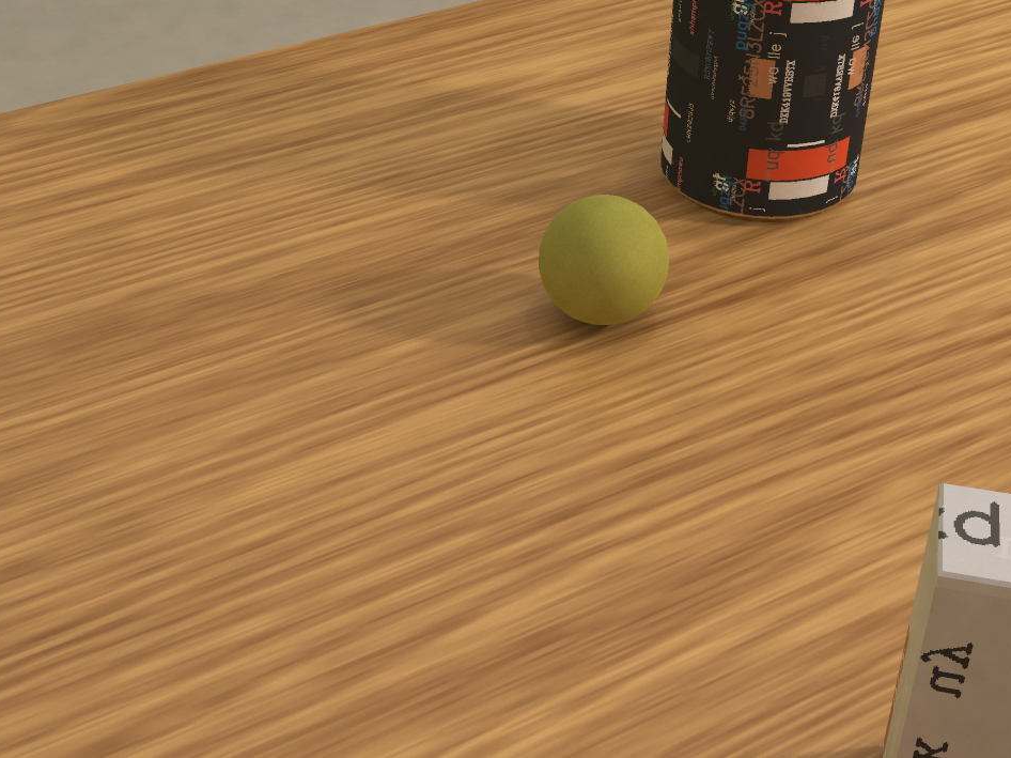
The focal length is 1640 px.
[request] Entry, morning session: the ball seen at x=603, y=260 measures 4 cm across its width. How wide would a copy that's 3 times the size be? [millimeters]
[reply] It works out to 120mm.
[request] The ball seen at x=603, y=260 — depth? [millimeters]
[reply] 500mm from the camera.
